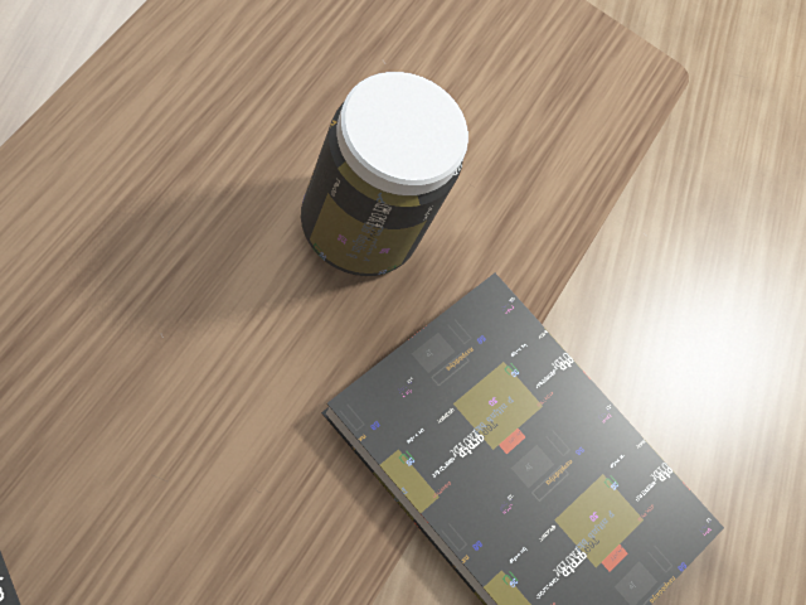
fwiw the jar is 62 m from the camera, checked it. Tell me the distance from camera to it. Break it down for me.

62 m can't be right, so I'll go by the picture.
True span ≈ 7.3 cm
Endpoints: (321, 150), (445, 199)
Apparent span = sqrt((445 - 321)^2 + (199 - 150)^2) = 133 px
Focal length ≈ 1160 px
Distance from the camera = focal length * true span / apparent span = 1160 * 7.3 / 133 = 63.7 cm
